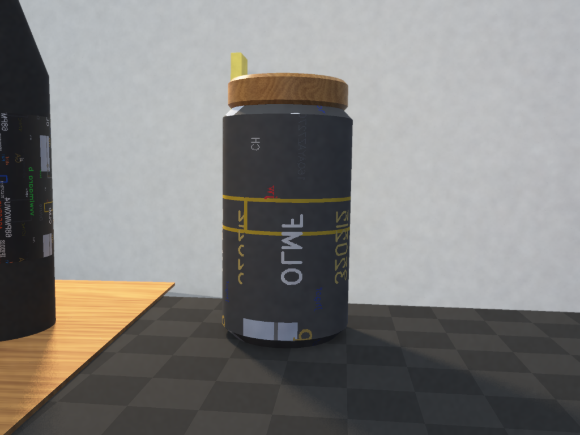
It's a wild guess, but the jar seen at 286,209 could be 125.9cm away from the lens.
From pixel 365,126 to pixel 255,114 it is 316.8cm.
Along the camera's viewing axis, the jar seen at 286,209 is 26.6cm out.
